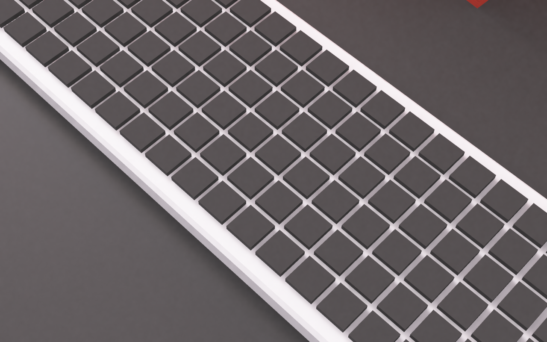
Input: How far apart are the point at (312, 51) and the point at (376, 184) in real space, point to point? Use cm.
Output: 8.6cm.
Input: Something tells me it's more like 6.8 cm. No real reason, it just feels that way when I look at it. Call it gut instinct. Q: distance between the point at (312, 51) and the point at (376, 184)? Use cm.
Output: 8.6cm.
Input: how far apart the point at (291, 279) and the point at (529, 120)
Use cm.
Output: 16.3cm.
